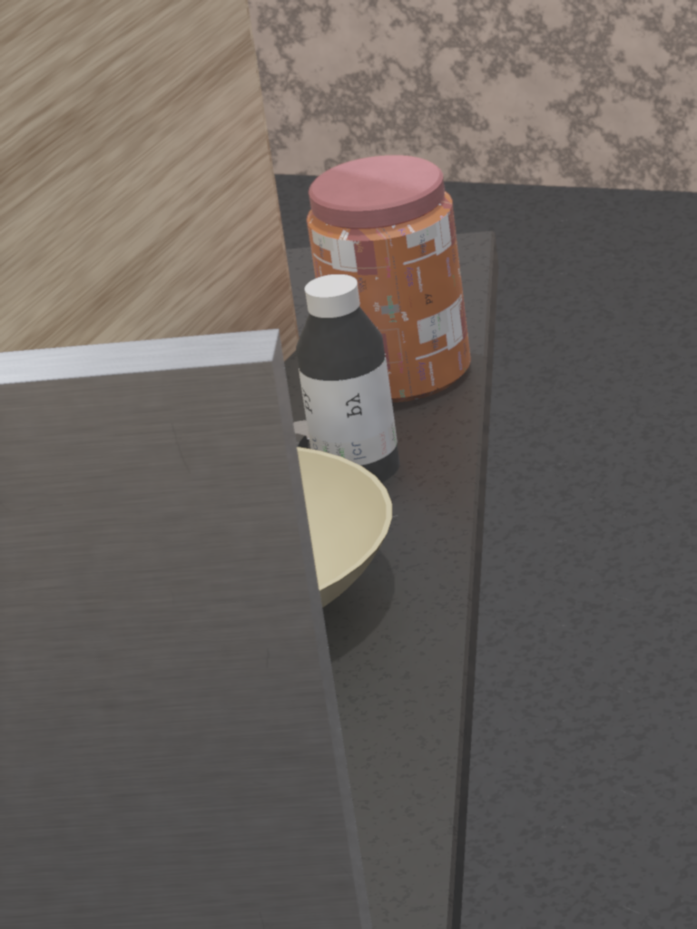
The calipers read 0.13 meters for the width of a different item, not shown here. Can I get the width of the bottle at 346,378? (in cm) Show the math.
Distance from the camera ≈ 156.6 cm
Endpoints: (302, 386), (386, 374)
Size in the image = √((386 - 302)² + (386 - 374)²) = 85 px
Focal length ≈ 2710 px
Physical size = distance from the camera × size in the image / focal length = 156.6 × 85 / 2710 = 4.9 cm
